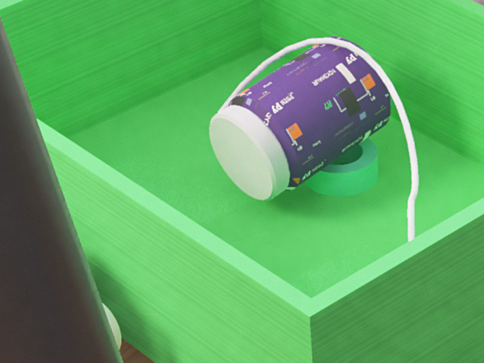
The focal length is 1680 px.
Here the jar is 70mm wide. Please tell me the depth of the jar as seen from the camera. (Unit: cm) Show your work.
Physical size ≈ 7.0 cm (given)
Edge pixels: (269, 74), (329, 164)
Apparent size = sqrt((329 - 269)^2 + (164 - 74)^2) = 108 px
Depth = focal length * physical size / apparent size = 1680 * 7.0 / 108 = 108.9 cm
